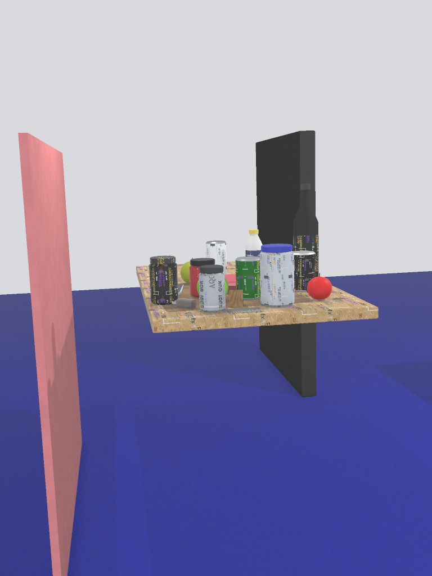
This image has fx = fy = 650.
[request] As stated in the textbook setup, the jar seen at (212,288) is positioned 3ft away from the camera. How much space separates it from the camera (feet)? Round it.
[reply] 3ft.
